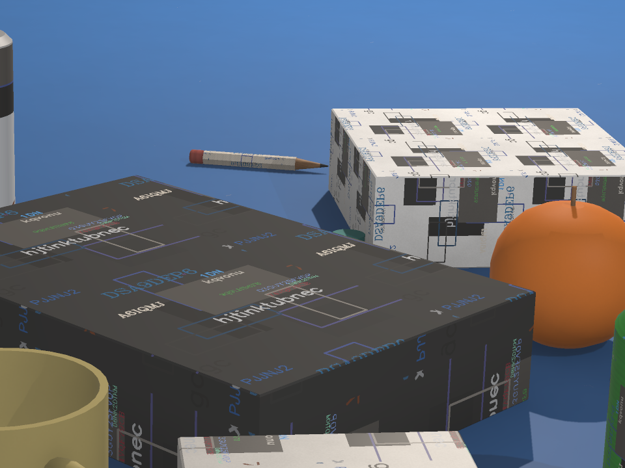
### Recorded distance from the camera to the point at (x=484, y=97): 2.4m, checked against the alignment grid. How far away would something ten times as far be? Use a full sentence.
That comes to 24m.

